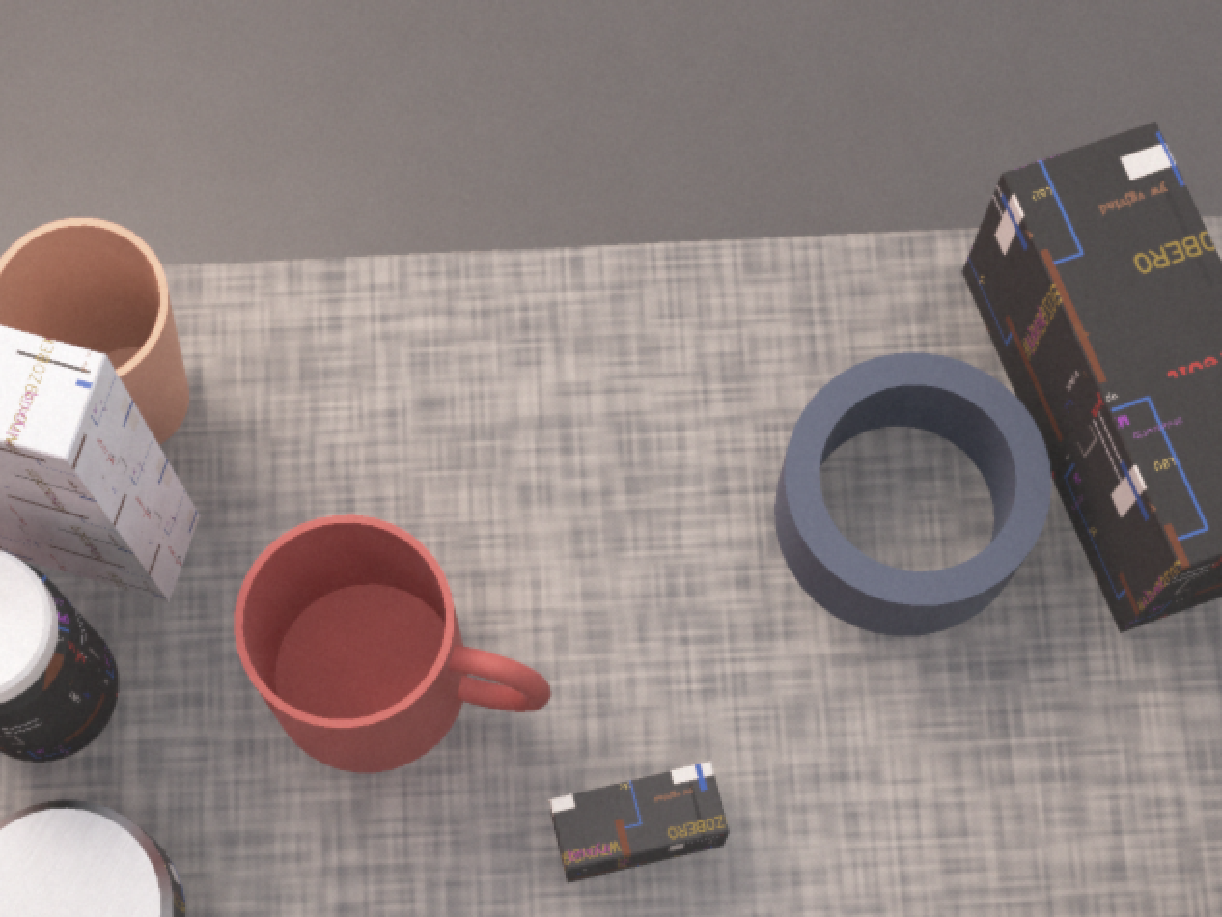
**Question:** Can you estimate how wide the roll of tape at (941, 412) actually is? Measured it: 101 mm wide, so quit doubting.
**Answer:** 101 mm

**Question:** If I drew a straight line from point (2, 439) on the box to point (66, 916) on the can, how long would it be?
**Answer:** Straight line: 200 mm.

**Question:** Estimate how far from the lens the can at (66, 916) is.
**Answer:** 811 mm from the camera.

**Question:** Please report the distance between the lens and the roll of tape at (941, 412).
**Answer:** The depth is 869 mm.

